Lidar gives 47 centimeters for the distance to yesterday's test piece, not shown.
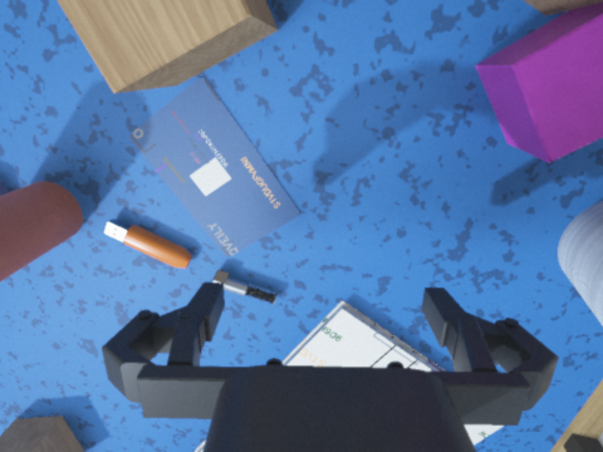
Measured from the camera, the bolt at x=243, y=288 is 21.6 centimeters away.
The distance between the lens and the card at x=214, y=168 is 19.7 centimeters.
